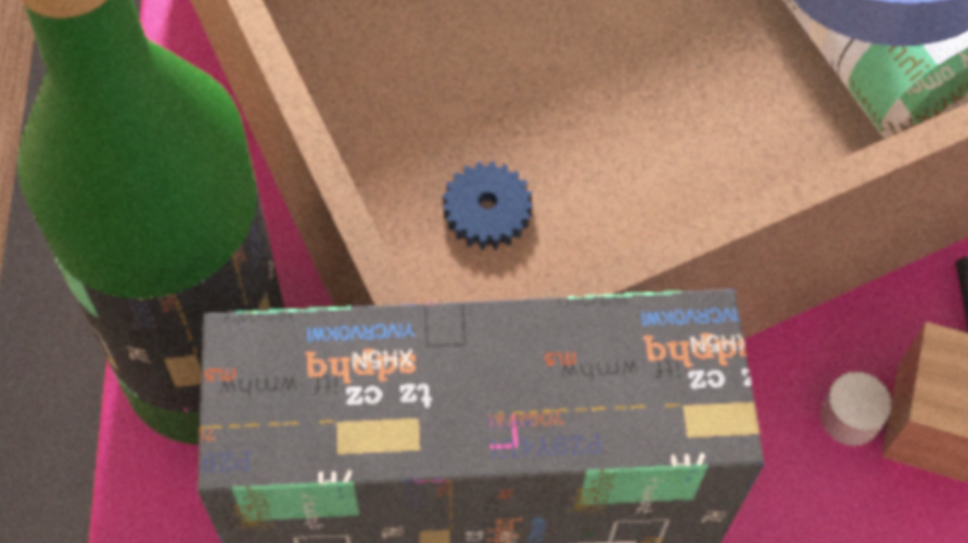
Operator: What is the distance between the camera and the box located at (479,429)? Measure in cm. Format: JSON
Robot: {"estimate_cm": 43.9}
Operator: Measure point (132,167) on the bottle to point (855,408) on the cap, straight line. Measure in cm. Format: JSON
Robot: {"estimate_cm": 33.2}
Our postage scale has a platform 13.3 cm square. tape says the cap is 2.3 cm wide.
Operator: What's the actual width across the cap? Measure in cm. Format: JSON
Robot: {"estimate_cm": 2.3}
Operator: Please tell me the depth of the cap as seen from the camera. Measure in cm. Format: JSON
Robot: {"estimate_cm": 61.2}
